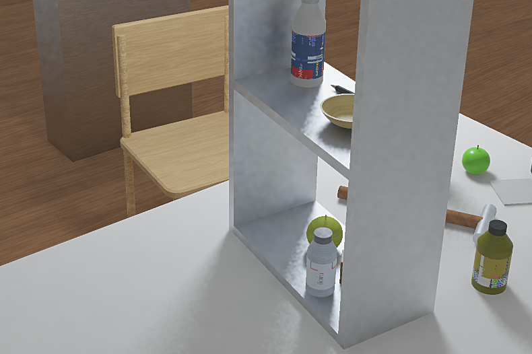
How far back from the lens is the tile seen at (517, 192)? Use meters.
1.8 metres

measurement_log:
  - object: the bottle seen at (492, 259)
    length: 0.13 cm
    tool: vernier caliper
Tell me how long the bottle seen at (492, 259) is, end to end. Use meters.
About 0.13 metres, going by the photo. Is 0.13 cm a typo?

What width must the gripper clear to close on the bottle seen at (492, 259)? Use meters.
0.06 metres

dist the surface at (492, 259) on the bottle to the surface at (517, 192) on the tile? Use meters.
0.36 metres

